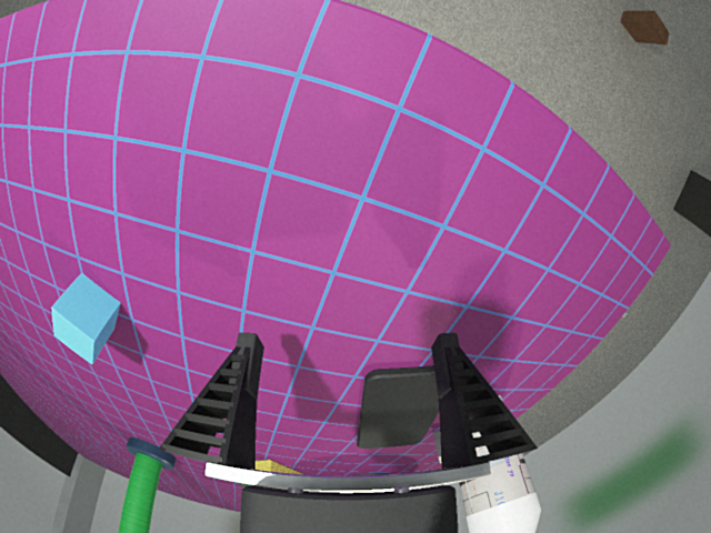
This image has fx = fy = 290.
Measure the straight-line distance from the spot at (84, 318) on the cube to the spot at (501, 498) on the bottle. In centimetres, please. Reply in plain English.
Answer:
Roughly 32 cm in a straight line.
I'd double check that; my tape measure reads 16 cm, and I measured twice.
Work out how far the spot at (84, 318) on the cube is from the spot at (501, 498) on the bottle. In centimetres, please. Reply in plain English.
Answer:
16 cm, going by the figure you gave.
